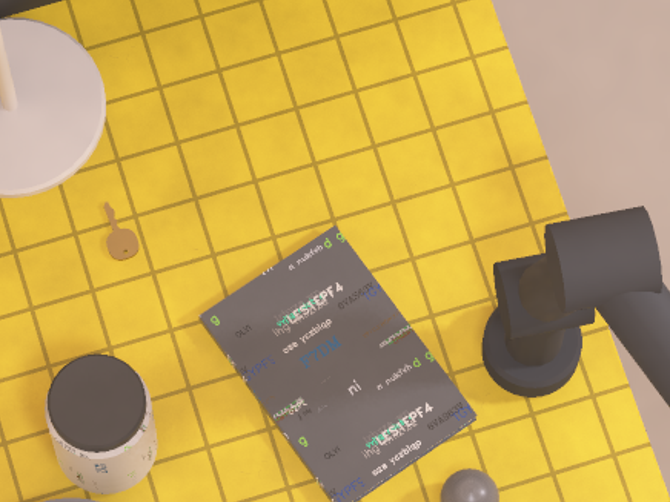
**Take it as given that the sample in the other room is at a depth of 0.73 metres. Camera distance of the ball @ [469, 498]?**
about 2.44 metres

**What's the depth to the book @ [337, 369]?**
about 2.51 metres

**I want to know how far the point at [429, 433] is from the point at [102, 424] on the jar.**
about 0.28 metres

